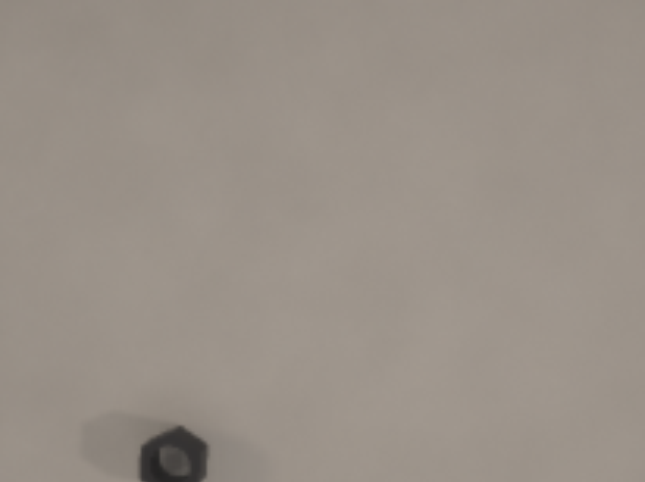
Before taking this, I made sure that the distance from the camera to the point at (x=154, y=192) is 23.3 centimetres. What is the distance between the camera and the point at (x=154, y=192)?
23.3 centimetres
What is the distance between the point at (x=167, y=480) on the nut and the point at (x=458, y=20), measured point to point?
15.2 centimetres
